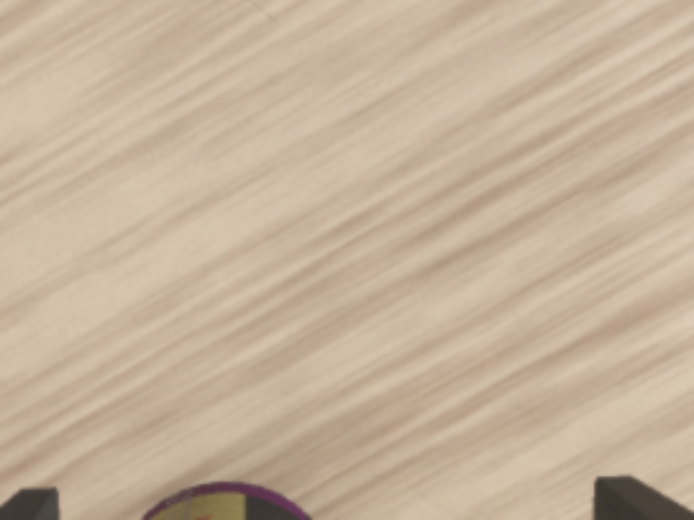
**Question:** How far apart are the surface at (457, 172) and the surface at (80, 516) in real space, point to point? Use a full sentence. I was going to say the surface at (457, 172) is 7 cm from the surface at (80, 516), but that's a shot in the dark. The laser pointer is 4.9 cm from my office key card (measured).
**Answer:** As the crow flies, the surface at (457, 172) to the surface at (80, 516) is 14.8 cm.

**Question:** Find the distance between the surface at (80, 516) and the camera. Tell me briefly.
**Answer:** The depth at the surface at (80, 516) is 26.2 cm.

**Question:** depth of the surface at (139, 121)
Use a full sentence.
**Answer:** Relative to the camera, the surface at (139, 121) sits at a depth of 25 cm.

